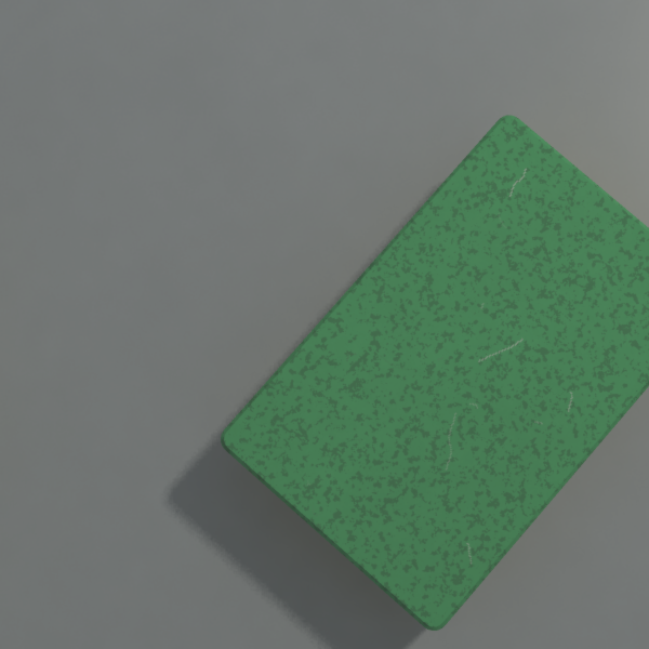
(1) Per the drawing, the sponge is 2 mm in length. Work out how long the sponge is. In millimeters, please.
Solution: That 2 mm doesn't fit this picture. I'd estimate 109 mm.
